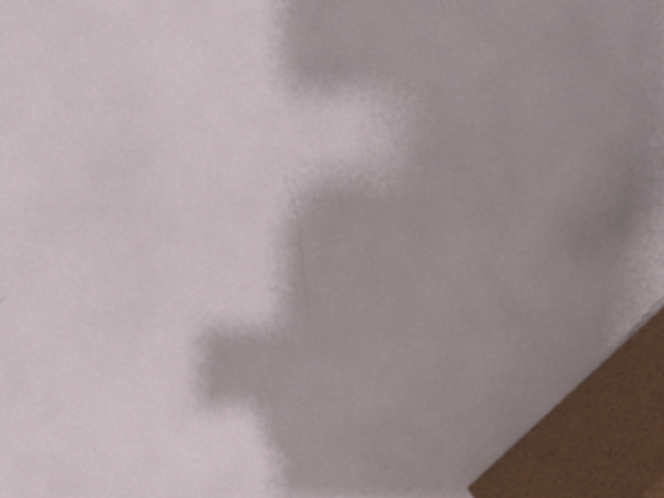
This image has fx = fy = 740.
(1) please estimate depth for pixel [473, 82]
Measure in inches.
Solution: The depth is 8.1 inches.
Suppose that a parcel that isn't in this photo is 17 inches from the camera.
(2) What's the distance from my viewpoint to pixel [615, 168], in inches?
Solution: It's about 8.1 inches away.
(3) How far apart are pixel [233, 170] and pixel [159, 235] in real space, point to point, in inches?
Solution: About 1.1 inches.
